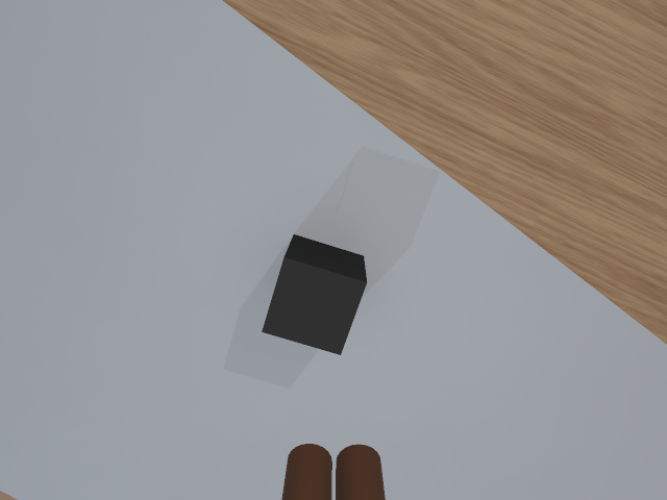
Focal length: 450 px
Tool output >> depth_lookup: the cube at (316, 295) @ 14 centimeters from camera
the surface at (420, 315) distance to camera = 17 centimeters.
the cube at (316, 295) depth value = 14 centimeters.
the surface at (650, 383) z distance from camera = 18 centimeters.
